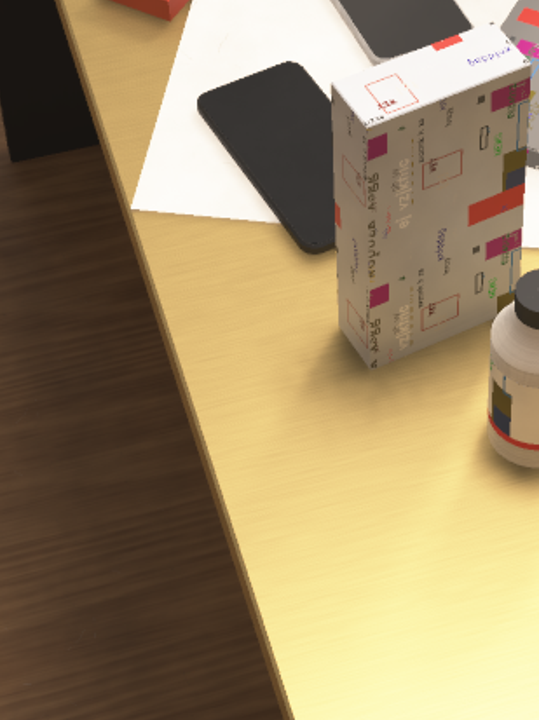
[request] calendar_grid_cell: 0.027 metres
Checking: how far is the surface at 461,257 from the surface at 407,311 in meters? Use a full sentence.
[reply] Between the surface at 461,257 and the surface at 407,311, the distance is 0.041 metres.
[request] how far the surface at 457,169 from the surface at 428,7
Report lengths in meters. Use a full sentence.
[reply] The direct distance between the surface at 457,169 and the surface at 428,7 works out to 0.289 metres.
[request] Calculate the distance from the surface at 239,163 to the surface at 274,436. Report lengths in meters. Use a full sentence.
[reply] The direct distance between the surface at 239,163 and the surface at 274,436 works out to 0.2 metres.
